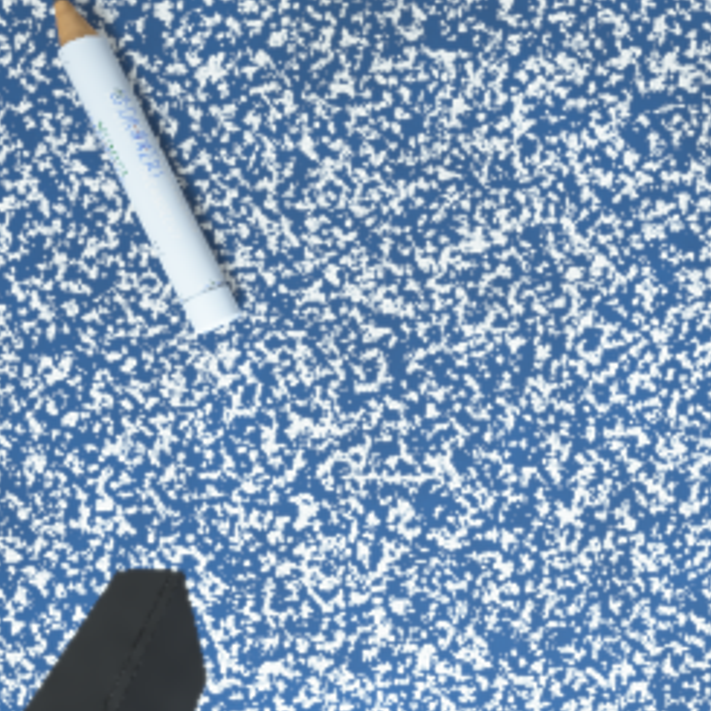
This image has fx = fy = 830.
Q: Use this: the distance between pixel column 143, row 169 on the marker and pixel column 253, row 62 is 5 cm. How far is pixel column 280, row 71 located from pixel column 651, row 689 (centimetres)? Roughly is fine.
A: 25 cm
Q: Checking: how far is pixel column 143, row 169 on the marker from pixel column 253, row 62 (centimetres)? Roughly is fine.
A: 5 cm
